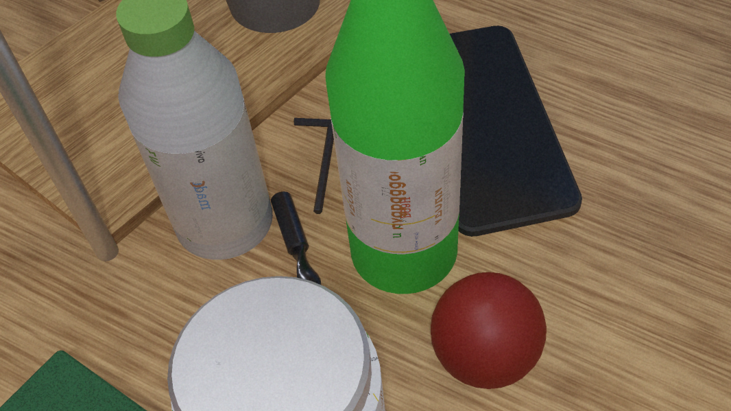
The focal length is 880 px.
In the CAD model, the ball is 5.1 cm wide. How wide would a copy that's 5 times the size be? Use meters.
0.255 m
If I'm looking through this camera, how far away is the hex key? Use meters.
0.489 m
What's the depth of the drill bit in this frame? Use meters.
0.452 m
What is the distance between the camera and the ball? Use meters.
0.378 m
